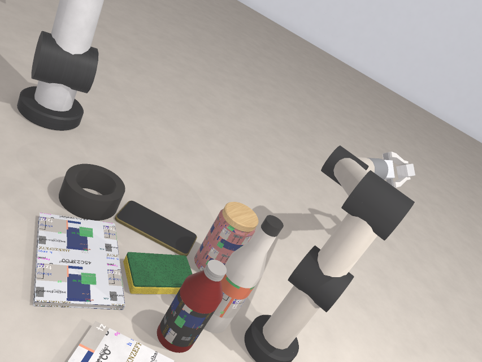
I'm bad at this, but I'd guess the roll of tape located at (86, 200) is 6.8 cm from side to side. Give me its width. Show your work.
Distance ~ 83.0 cm
Edge pixels: (62, 182), (119, 202)
Apparent size = sqrt((119 - 62)**2 + (202 - 182)**2) = 60 px
Focal length ~ 450 px
True size = distance * apparent size / focal length = 83.0 * 60 / 450 = 11.1 cm
